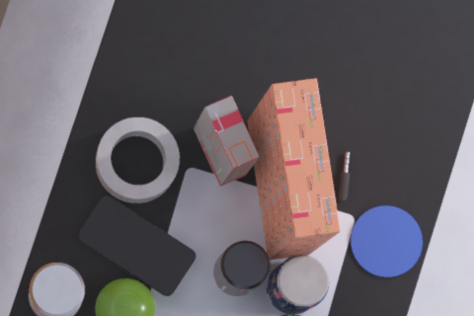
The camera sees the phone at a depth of 317 centimetres.
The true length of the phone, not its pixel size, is 15 centimetres.
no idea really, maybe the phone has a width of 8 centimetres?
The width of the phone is 7 centimetres.
